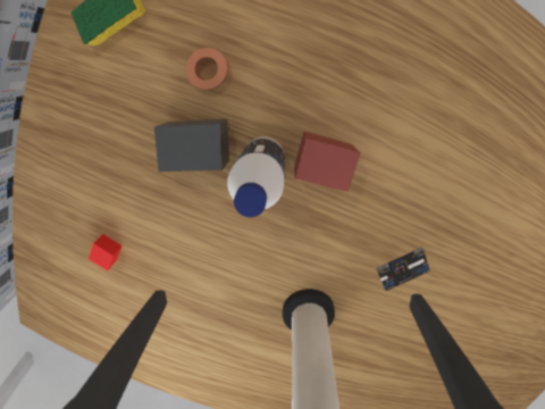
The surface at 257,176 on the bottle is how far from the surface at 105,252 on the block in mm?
Approx. 332 mm.
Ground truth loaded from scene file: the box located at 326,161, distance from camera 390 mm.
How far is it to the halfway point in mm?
195 mm.
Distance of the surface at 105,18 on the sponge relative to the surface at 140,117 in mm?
Approx. 148 mm.
